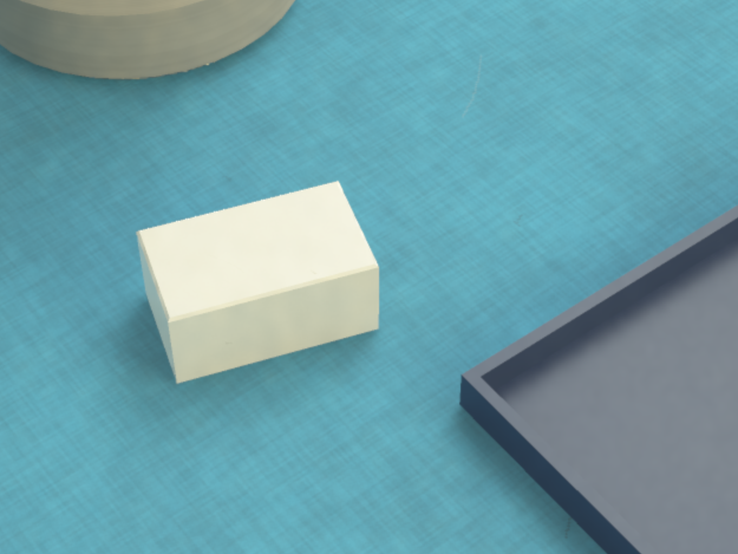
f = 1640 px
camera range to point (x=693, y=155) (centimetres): 53
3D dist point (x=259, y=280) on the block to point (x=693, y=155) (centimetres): 16
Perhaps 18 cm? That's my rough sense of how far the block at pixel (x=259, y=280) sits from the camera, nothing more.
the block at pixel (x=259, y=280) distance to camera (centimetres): 46
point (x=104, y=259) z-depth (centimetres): 50
